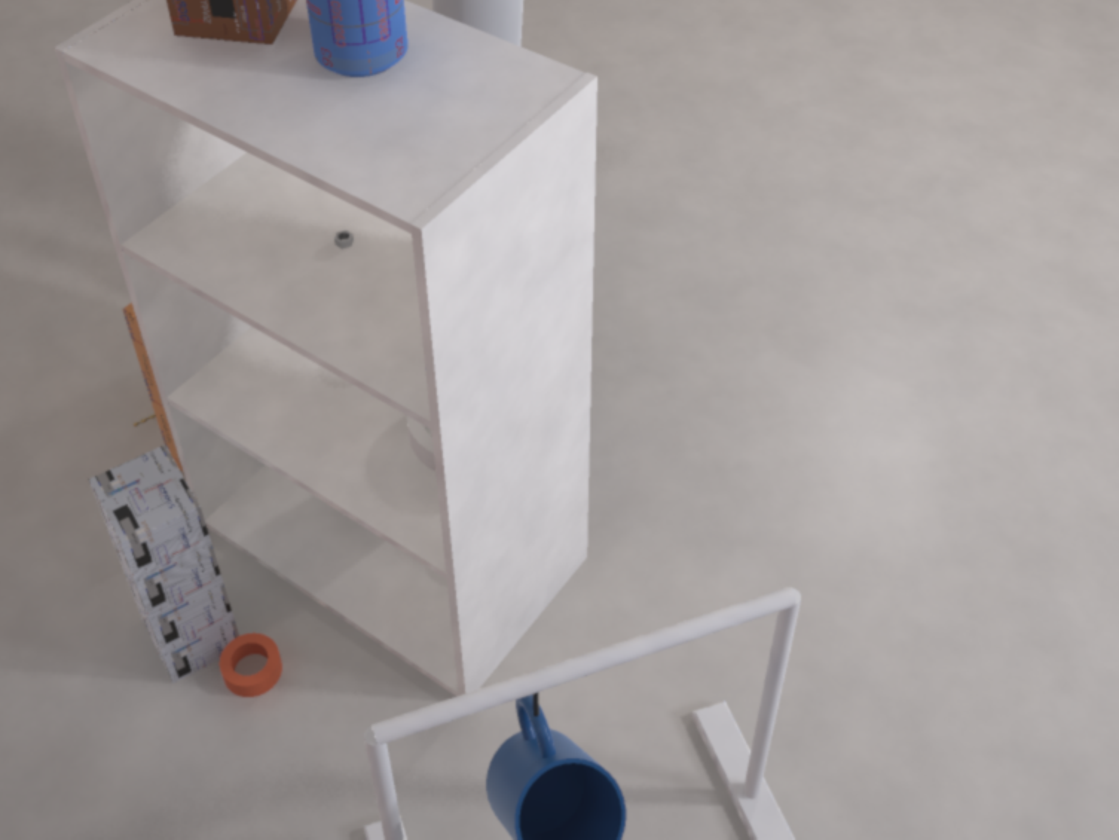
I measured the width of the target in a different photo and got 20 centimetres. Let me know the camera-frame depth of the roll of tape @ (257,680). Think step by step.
Physical size ≈ 5.3 cm
Edges: (220, 665), (281, 665)
Size in pixels = 281 - 220 = 61 px
Focal length ≈ 1380 px
Depth = focal length * physical size / size in pixels = 1380 * 5.3 / 61 = 119.9 cm
